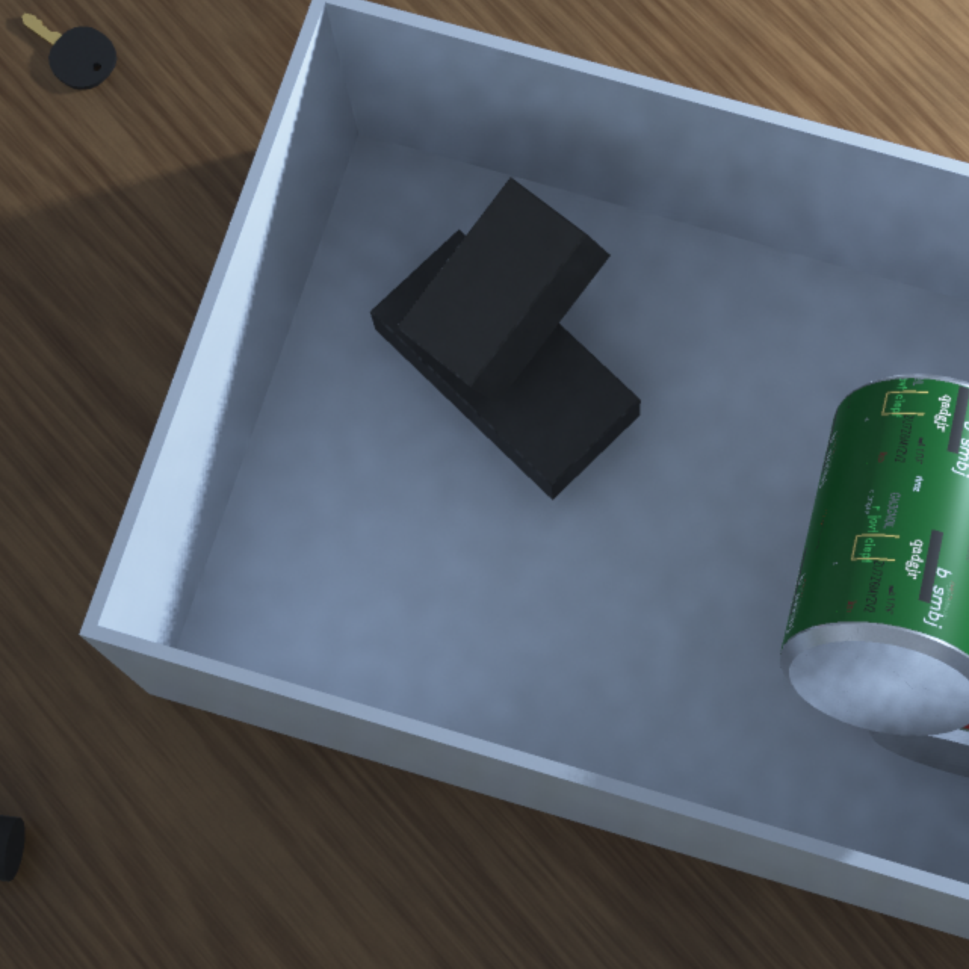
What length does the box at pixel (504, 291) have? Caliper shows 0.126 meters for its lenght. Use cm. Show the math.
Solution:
True span = 12.6 cm (your figure)
There's nothing to calculate: the length is 12.6 cm.
